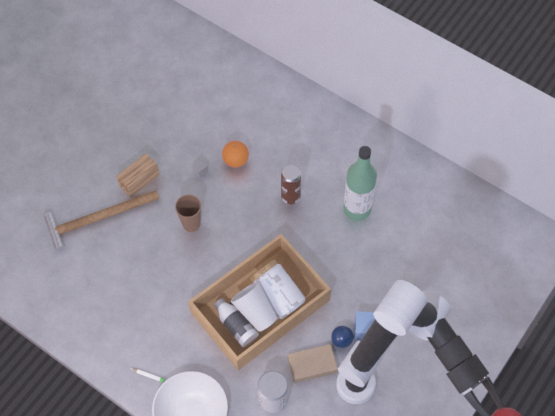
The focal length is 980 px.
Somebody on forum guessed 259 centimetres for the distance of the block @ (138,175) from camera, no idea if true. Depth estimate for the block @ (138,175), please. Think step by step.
Real size ~ 6.8 cm
Opposite edges: (130, 165), (145, 184)
Size in the image = sqrt((145 - 130)**2 + (184 - 165)**2) = 24 px
Distance from the camera = focal length * real size / size in the image = 980 * 6.8 / 24 = 277.7 cm
